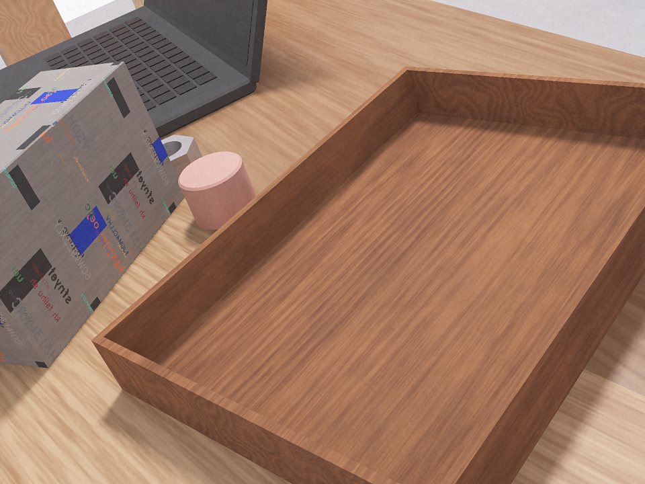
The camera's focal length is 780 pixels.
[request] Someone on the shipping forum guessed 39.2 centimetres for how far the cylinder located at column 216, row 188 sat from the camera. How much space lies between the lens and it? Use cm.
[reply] 47.1
